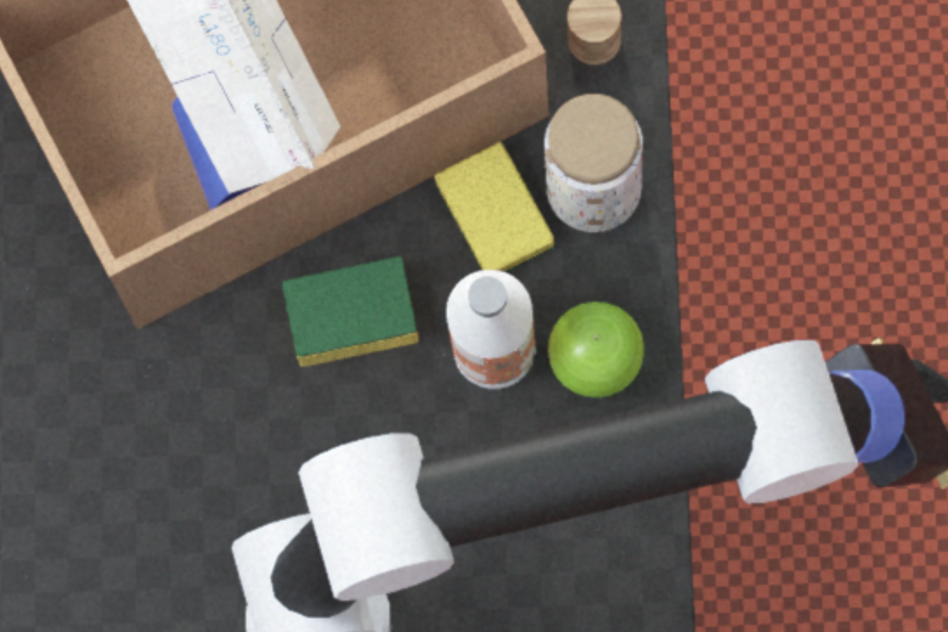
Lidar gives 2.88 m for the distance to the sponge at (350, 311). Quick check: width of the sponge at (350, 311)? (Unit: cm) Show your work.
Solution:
Depth: about 288.0 cm, as given
Opposite edges: (341, 270), (359, 354)
Span in the image = sqrt((359 - 341)^2 + (354 - 270)^2) = 86 px
Focal length: about 3580 px
True span = depth * span in the image / focal length = 288.0 * 86 / 3580 = 6.9 cm
